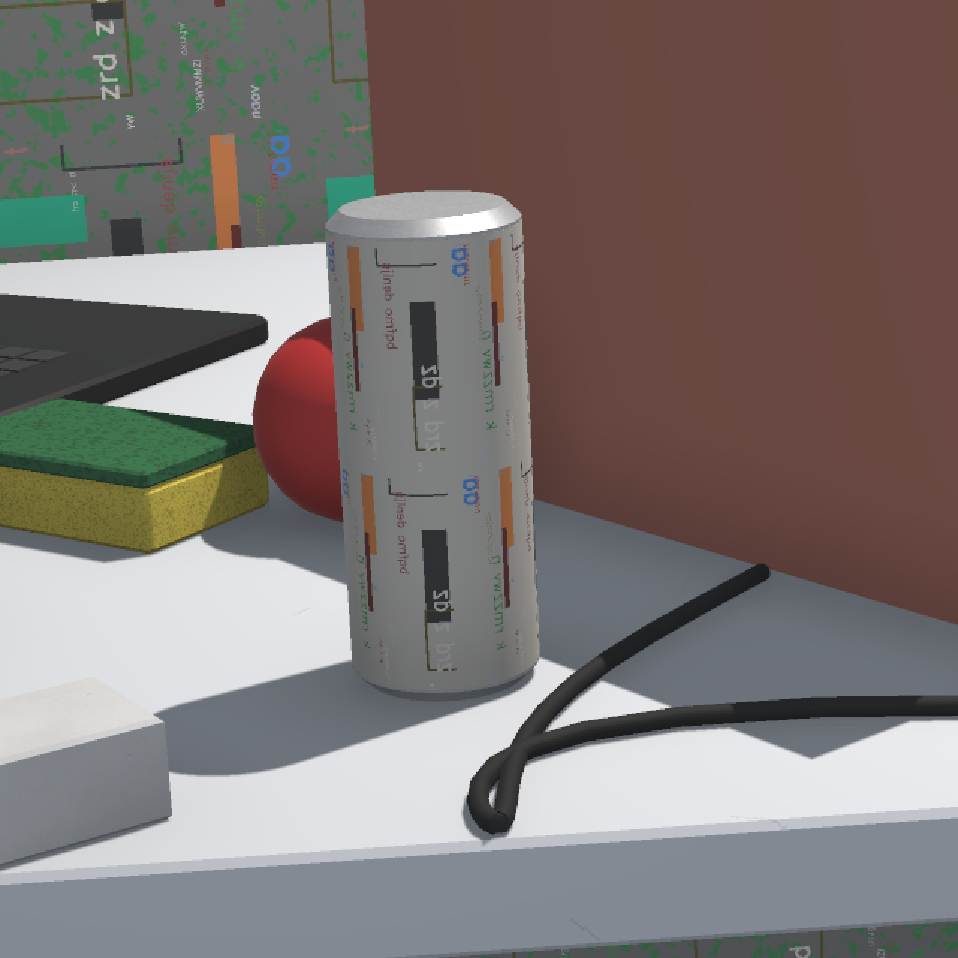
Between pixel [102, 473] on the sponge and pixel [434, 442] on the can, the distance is 20.2 centimeters.
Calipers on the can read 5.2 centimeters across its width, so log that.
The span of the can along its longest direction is 13.8 centimeters.
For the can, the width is 5.2 centimeters.
